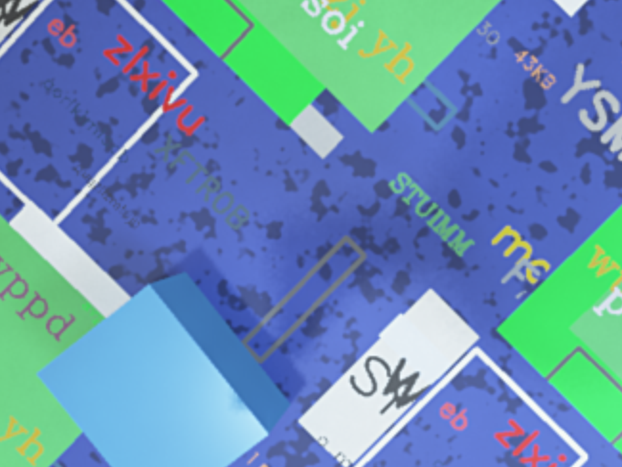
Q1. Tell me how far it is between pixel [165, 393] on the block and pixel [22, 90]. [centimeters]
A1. 9.9

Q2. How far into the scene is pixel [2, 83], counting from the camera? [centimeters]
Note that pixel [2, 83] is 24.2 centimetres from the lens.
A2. 24.2

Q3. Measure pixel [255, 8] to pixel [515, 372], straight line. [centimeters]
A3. 12.7

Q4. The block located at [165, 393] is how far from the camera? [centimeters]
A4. 21

